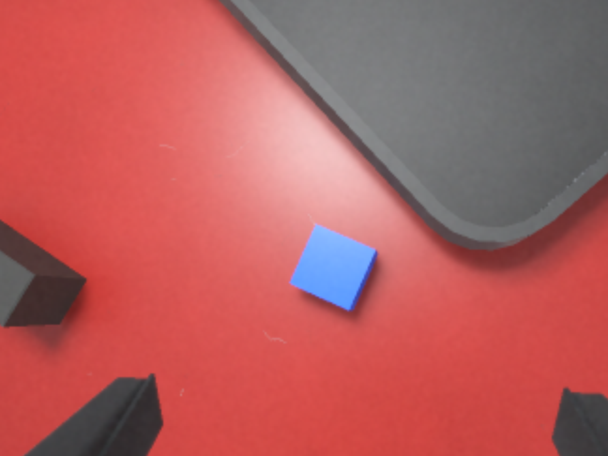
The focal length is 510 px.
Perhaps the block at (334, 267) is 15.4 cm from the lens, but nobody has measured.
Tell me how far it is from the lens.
Around 22.3 cm
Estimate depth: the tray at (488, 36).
Around 23.9 cm
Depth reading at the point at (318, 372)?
Around 23.5 cm
